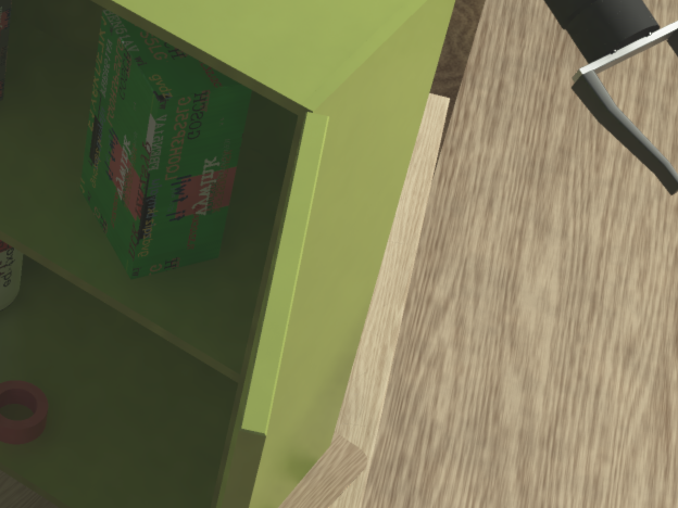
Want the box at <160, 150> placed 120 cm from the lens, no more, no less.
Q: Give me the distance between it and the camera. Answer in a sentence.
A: Relative to the camera, the box at <160, 150> sits at a depth of 137 cm.
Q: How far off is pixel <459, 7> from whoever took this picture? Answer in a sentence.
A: Seen from the camera, pixel <459, 7> lies at a depth of 205 cm.
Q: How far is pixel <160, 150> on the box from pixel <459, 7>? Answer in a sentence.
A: The distance from pixel <160, 150> on the box to pixel <459, 7> is 74 cm.
